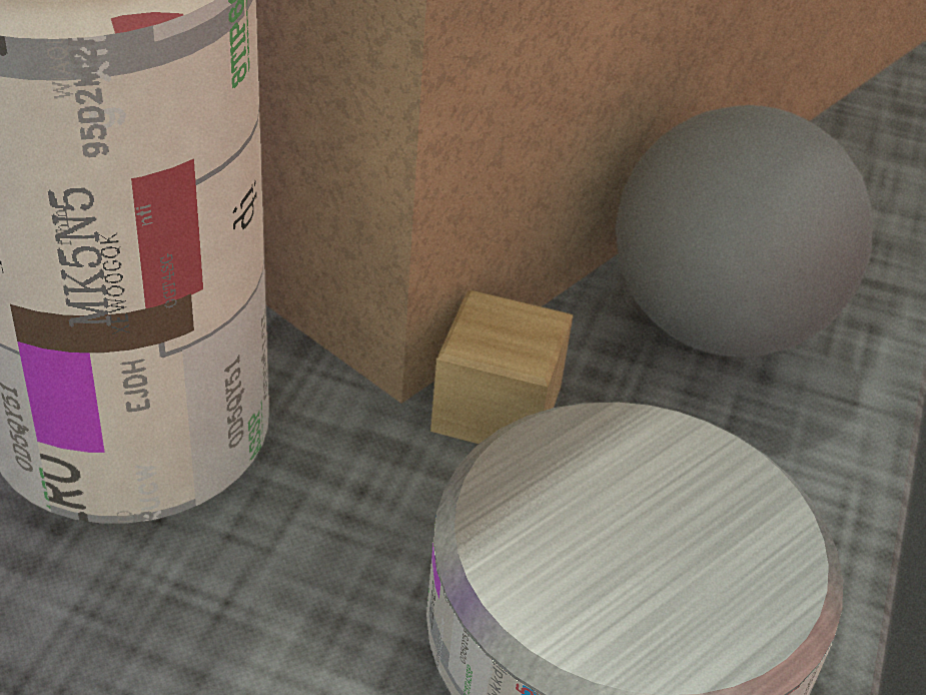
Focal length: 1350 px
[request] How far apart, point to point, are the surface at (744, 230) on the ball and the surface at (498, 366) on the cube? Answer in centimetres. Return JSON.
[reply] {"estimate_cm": 6.9}
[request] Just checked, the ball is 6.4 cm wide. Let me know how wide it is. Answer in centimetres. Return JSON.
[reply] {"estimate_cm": 6.4}
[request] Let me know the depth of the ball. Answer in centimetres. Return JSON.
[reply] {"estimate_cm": 32.6}
